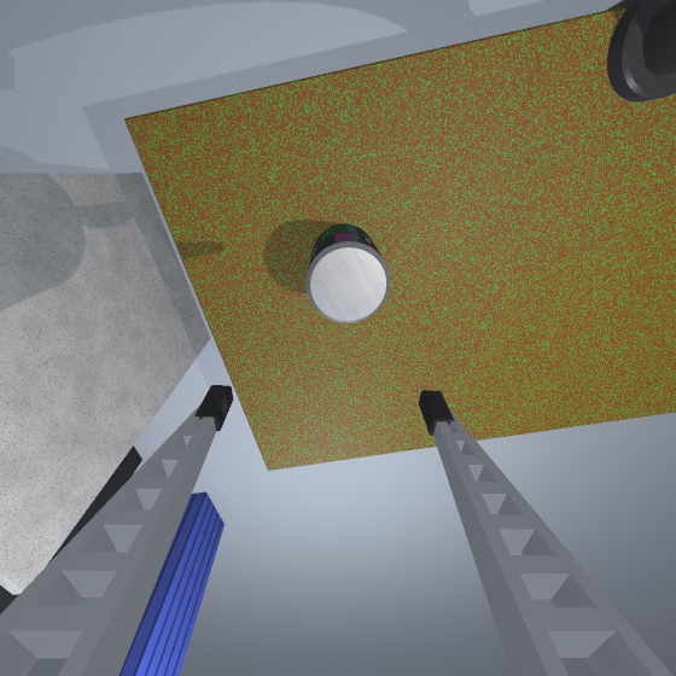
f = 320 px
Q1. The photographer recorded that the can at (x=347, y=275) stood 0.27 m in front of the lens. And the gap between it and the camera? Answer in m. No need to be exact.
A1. That's 0.27 m.

